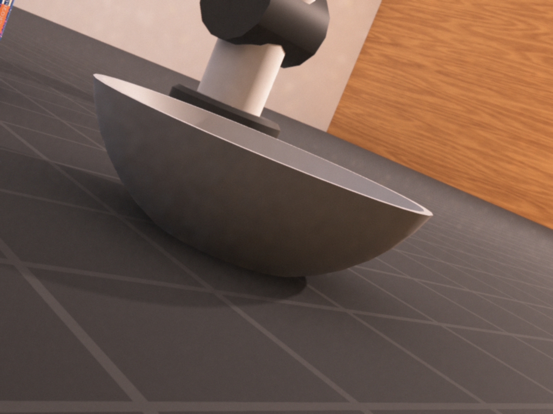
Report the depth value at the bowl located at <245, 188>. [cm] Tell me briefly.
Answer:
About 19.5 centimetres from the camera.
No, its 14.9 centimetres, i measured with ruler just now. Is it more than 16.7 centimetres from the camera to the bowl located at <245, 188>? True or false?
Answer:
False
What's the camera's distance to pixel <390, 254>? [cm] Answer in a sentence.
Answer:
That's 30 centimetres.
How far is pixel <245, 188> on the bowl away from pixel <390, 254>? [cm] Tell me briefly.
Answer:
16.2 centimetres
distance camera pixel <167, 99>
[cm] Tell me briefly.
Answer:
21.8 centimetres from the camera.
